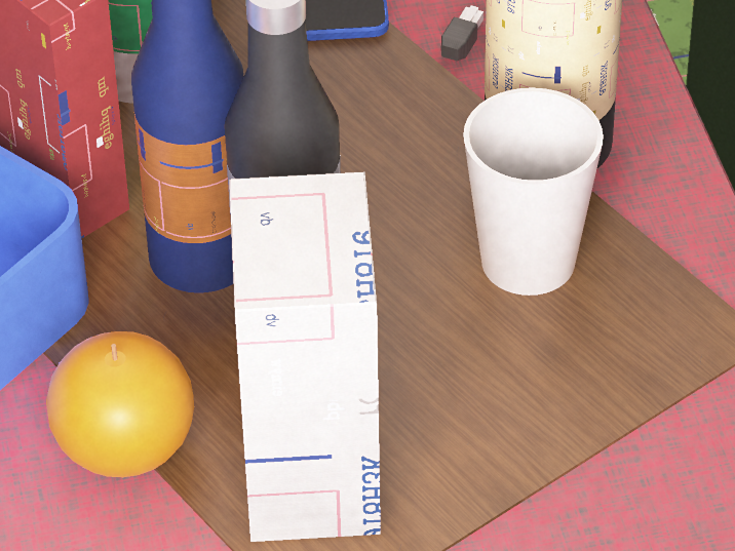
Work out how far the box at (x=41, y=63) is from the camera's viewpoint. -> about 1.55 metres
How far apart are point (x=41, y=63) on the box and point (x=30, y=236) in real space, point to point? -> about 0.12 metres
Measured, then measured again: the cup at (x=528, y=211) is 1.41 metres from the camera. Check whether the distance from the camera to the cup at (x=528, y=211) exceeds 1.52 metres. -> no
